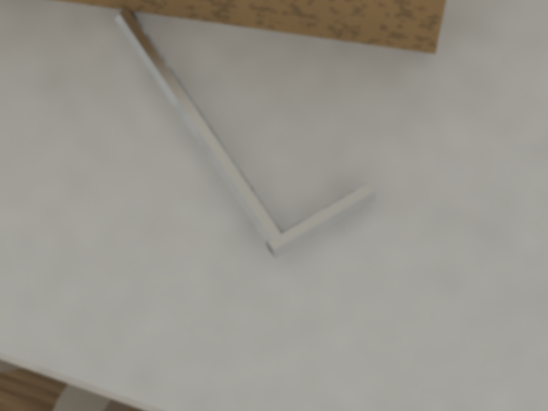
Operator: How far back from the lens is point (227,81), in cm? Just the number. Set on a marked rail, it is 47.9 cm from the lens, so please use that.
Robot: 47.9
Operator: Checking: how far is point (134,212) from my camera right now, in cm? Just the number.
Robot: 46.1
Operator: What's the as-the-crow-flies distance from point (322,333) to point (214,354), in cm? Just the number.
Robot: 3.2
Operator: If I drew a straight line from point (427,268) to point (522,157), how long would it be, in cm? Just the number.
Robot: 4.8
